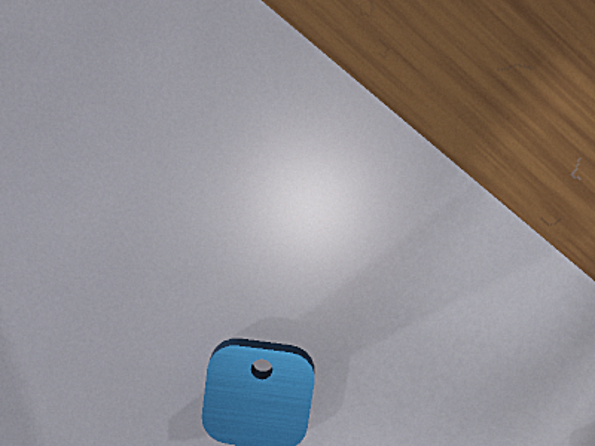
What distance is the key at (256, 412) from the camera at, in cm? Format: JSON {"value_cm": 13.1}
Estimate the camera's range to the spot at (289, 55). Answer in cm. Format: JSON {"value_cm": 12.1}
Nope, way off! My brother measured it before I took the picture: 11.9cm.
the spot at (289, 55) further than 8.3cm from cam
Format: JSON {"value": true}
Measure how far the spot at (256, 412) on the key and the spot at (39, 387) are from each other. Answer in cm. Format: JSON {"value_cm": 4.1}
